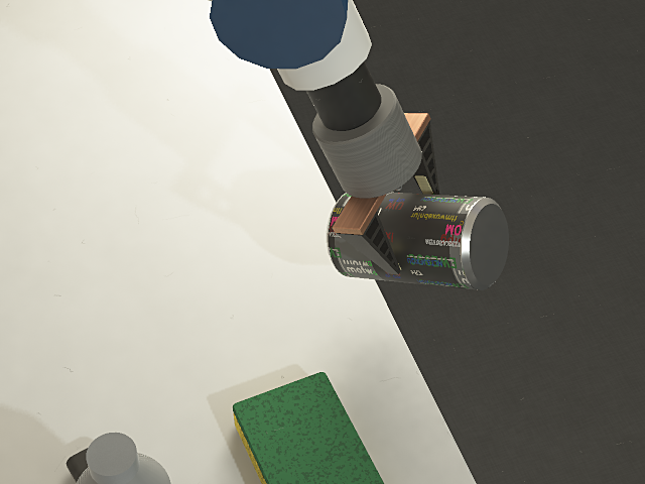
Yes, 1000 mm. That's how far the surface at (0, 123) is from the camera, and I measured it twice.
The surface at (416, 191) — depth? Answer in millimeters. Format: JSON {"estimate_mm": 1998}
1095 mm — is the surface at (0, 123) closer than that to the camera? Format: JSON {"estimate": true}
